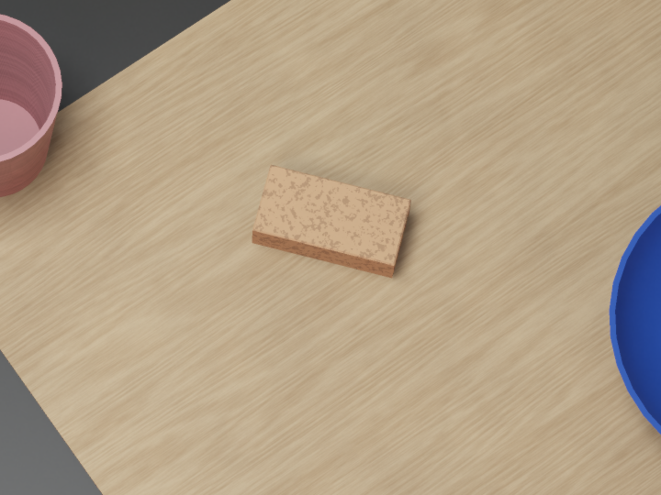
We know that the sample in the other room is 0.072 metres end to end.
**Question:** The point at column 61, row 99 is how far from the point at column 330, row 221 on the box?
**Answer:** around 0.16 metres

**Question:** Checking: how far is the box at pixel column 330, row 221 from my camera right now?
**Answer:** around 1.49 metres

